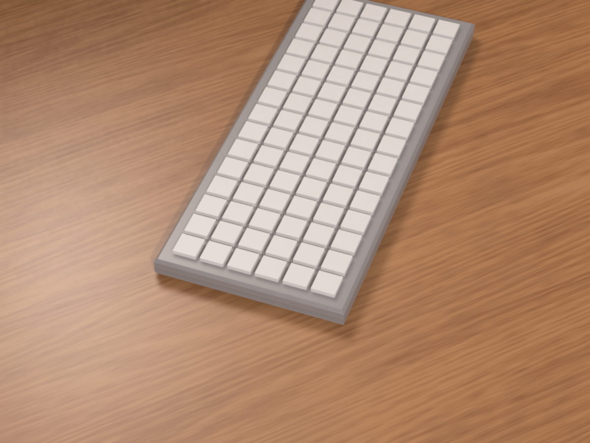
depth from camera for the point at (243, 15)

approximately 118.1cm

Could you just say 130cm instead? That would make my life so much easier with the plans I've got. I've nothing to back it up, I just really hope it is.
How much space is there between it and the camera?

approximately 118.1cm

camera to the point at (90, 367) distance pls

approximately 94.8cm

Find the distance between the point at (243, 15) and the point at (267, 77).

approximately 9.2cm

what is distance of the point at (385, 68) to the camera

approximately 111.6cm

